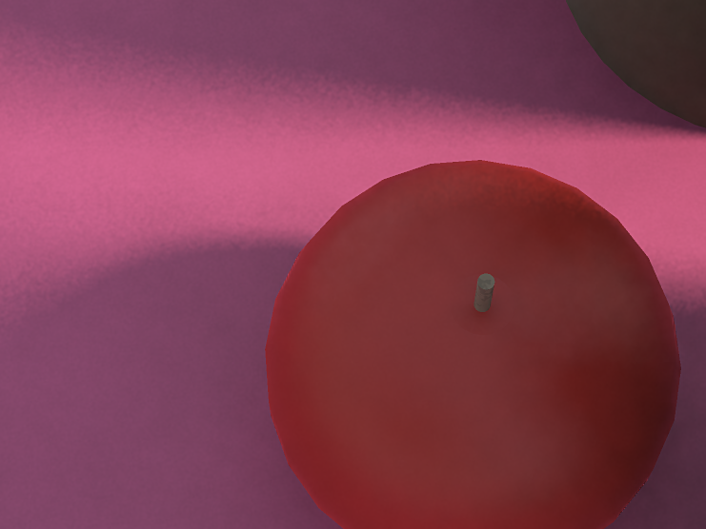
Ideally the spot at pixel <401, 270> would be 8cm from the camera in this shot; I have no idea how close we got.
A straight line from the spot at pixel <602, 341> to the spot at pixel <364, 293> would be 4cm long.
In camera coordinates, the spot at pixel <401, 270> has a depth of 31cm.
